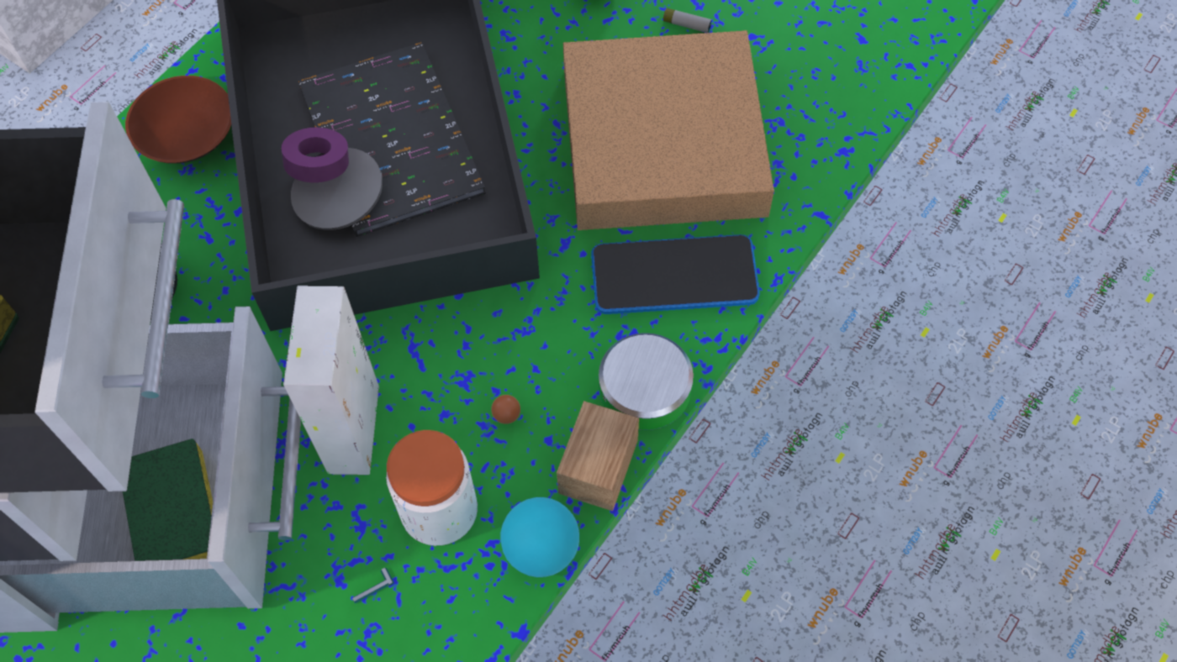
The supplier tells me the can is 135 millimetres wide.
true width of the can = 135 millimetres
